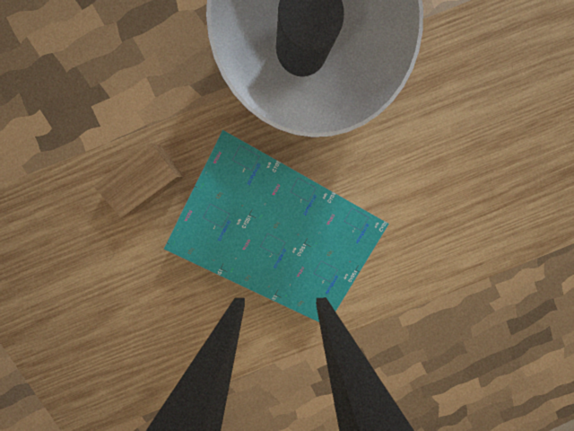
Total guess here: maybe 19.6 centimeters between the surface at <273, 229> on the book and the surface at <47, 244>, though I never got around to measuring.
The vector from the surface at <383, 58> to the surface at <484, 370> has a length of 39.3 centimeters.
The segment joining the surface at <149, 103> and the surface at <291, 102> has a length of 13.7 centimeters.
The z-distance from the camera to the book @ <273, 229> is 24.4 centimeters.
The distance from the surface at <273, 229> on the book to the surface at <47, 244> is 23.5 centimeters.
